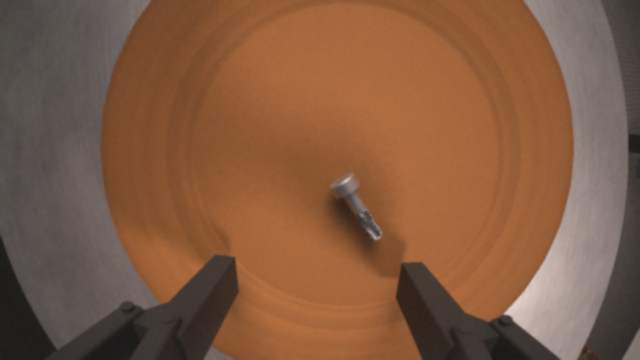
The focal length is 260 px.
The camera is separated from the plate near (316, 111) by 0.104 m.
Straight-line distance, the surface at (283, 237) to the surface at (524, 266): 0.129 m.
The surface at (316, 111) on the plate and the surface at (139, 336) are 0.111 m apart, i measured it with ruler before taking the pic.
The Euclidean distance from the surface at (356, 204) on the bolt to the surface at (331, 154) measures 0.025 m.
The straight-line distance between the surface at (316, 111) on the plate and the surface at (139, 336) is 0.111 m.
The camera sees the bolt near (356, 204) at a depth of 0.11 m.
